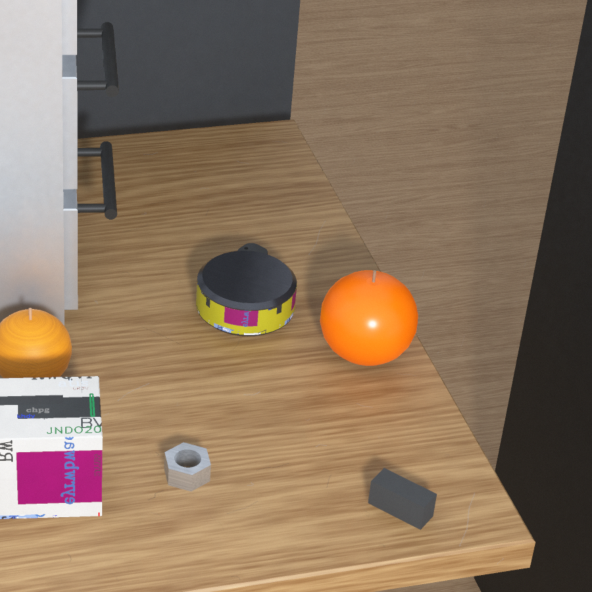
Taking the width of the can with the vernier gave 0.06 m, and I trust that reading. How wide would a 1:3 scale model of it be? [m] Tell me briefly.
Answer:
It works out to 0.02 m.
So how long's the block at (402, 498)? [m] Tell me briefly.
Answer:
The overall length of the block at (402, 498) works out to 0.04 m.
